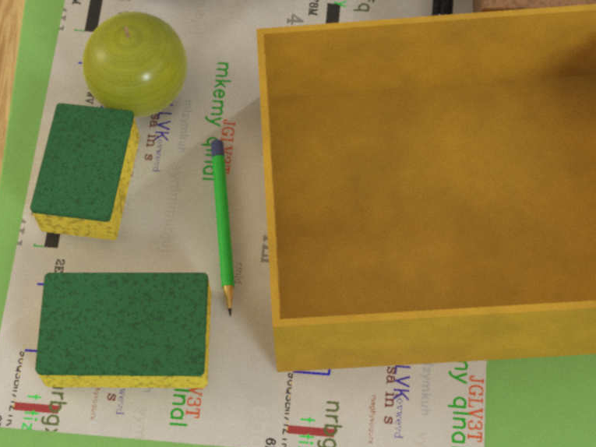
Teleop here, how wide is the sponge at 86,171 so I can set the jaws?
Looks like 6.5 centimetres.
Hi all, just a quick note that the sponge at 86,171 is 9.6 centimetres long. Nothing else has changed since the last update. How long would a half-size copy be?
It works out to 4.8 centimetres.
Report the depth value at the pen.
Depth: 88.3 centimetres.
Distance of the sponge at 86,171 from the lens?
It's 87.7 centimetres away.
